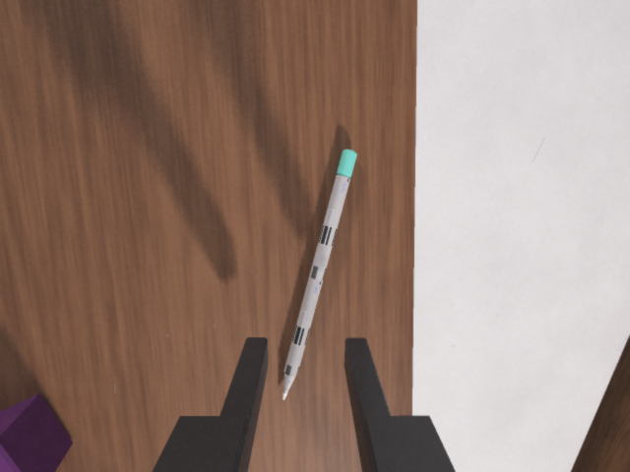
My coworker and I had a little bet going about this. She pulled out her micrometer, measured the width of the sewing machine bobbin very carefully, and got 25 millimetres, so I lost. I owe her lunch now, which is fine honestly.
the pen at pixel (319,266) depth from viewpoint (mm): 168
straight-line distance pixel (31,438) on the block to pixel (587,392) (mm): 339
